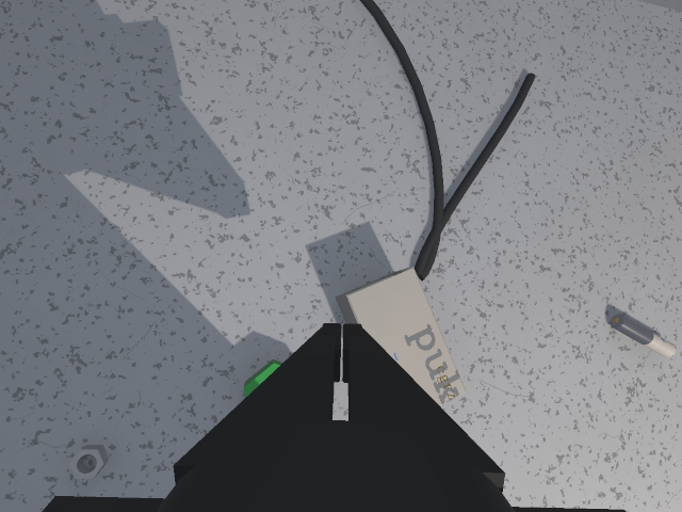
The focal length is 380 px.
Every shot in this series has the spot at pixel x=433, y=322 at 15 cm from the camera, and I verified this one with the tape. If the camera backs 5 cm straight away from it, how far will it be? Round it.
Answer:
20 cm
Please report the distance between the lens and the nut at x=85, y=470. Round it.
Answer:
14 cm
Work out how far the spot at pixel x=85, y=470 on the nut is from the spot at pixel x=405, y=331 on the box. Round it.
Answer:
13 cm
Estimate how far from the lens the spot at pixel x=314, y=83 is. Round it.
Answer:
18 cm
